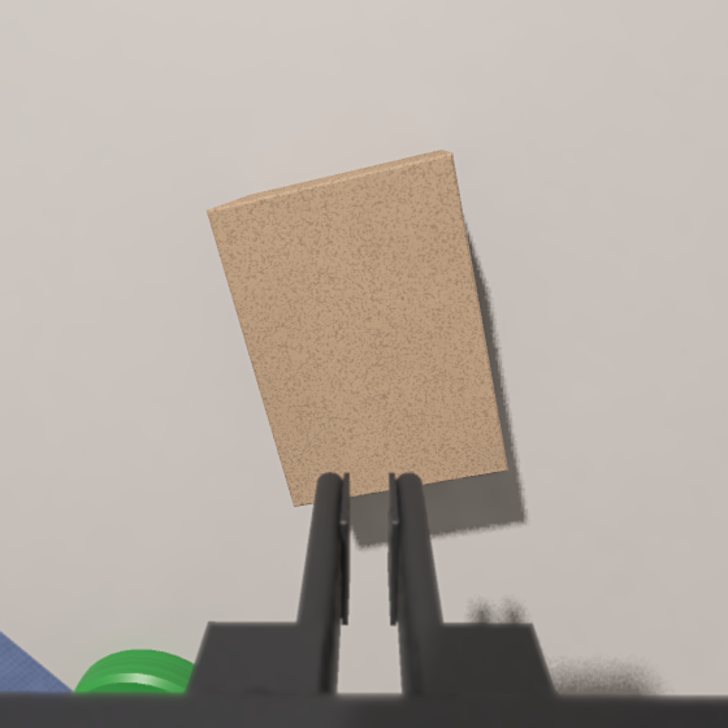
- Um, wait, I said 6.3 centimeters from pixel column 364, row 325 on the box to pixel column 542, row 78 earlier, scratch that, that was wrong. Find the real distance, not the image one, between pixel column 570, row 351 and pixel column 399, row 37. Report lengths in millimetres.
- Approximately 147 mm.
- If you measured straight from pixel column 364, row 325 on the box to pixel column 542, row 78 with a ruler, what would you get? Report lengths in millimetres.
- It comes to 123 mm.
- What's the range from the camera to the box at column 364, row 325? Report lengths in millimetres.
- Its depth is about 221 mm.
